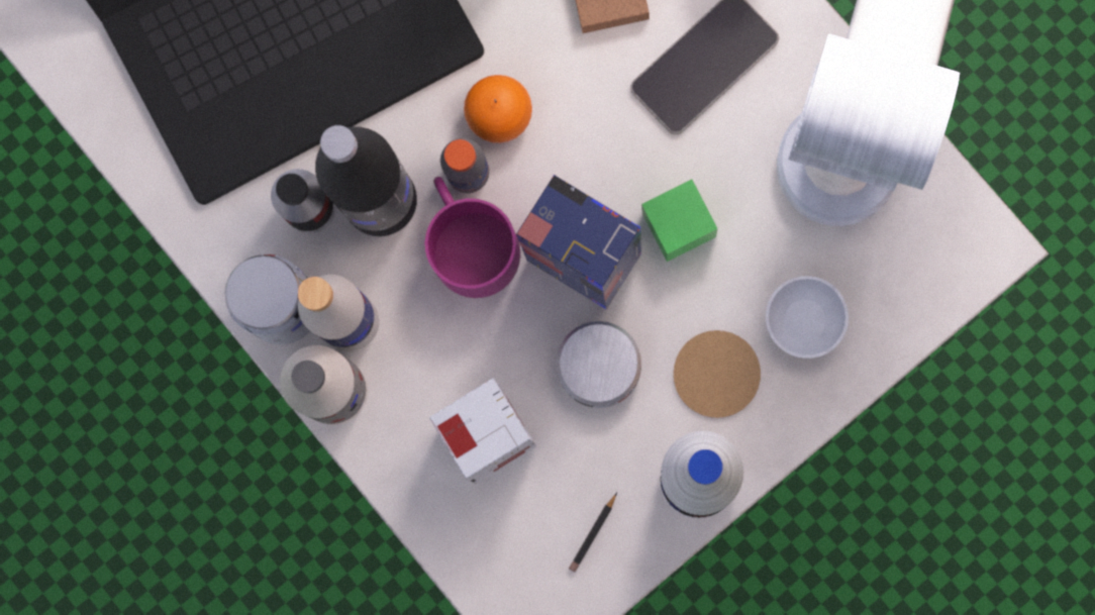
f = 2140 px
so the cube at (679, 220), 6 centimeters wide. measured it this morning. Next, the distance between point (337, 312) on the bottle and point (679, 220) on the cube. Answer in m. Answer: 0.37 m.
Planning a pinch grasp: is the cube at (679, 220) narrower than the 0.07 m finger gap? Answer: Yes.
